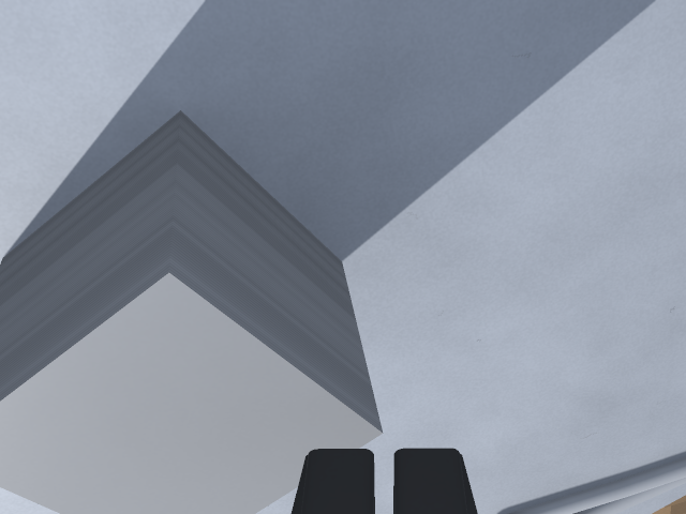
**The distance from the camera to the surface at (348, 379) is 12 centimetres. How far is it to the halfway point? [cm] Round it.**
6 centimetres

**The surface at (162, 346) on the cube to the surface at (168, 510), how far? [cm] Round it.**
4 centimetres

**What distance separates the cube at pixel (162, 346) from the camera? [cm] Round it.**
10 centimetres

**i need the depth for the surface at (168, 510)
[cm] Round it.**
12 centimetres

